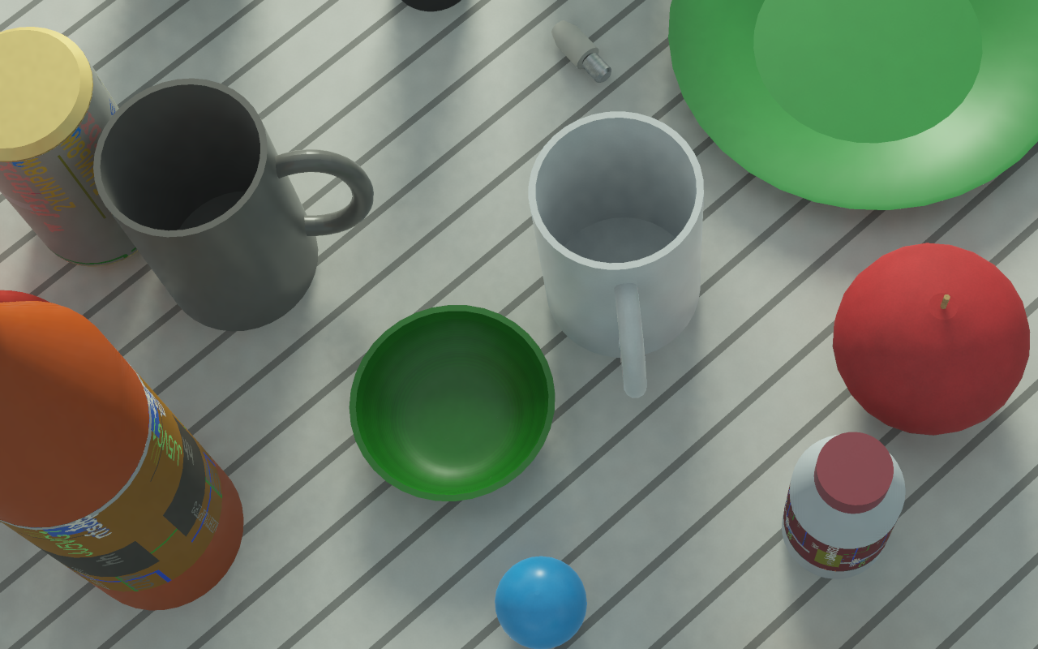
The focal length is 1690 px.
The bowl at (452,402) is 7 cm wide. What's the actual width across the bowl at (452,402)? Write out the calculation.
Physical size = 7.0 cm, as given
Answer: 7.0 cm
